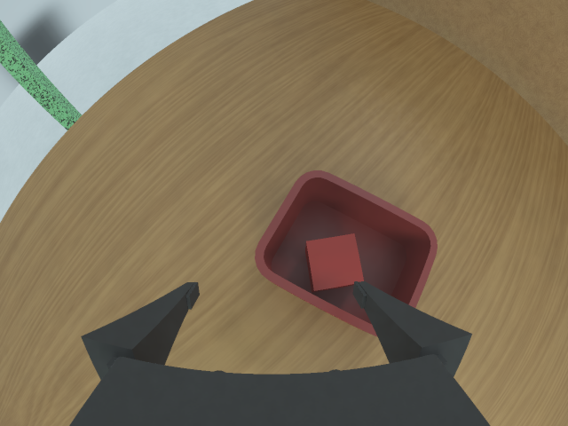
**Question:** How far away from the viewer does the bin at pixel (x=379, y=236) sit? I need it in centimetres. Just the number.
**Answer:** 23

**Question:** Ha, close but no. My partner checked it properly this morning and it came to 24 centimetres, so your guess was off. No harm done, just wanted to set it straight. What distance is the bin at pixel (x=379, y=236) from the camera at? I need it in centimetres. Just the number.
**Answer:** 24

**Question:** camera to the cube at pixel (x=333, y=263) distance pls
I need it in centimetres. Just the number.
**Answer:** 19.5

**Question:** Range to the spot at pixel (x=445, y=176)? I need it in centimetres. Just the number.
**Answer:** 26.1

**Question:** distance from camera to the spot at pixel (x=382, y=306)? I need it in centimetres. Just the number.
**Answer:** 11.6

